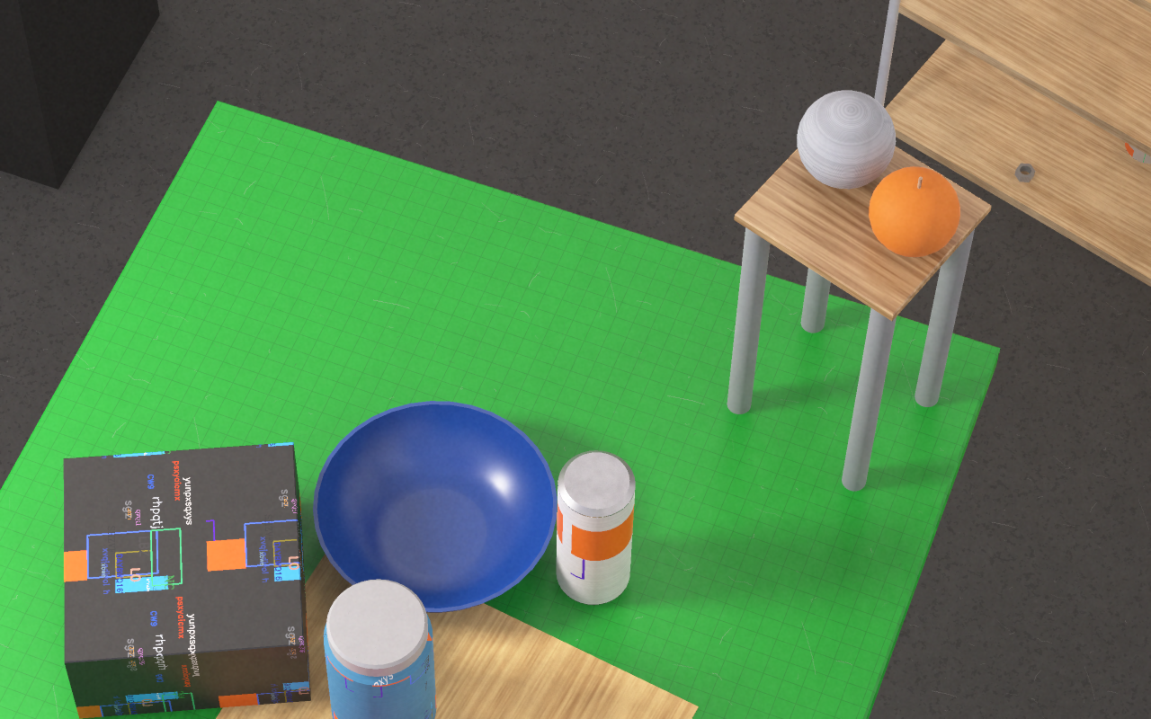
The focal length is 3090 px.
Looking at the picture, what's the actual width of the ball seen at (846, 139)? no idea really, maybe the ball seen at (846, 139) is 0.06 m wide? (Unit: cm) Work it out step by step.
Distance ~ 207.7 cm
Edge pixels: (811, 174), (880, 105)
Size in the image = sqrt((880 - 811)**2 + (174 - 105)**2) = 98 px
Physical size = distance * size in the image / focal length = 207.7 * 98 / 3090 = 6.6 cm
